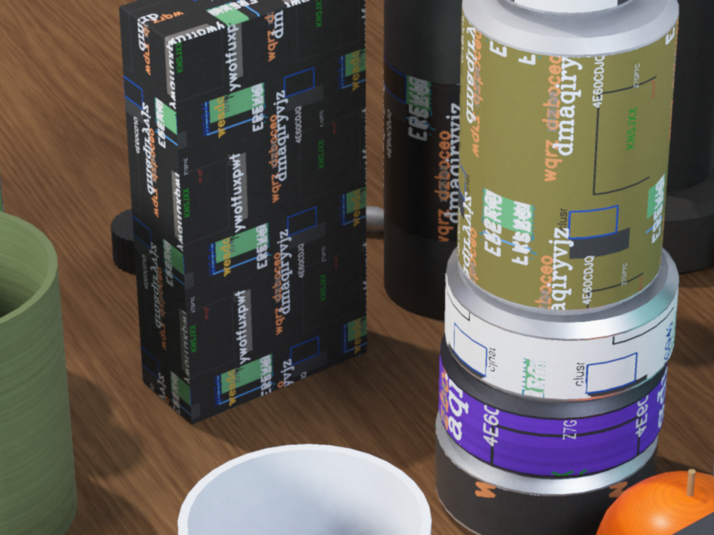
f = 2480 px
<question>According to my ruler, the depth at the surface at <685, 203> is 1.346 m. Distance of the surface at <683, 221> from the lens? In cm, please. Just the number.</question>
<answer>134.1</answer>
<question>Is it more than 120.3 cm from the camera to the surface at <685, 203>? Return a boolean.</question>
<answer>true</answer>
